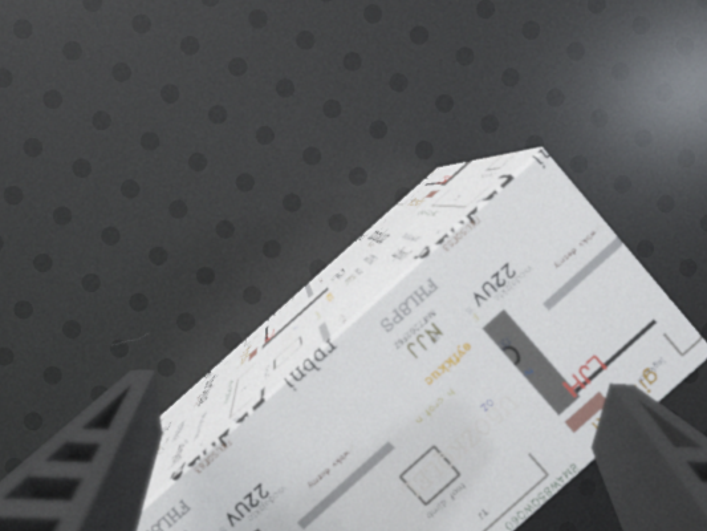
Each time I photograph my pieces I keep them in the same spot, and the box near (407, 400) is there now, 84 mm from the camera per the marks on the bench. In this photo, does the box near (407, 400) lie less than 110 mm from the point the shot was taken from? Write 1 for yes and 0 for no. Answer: 1
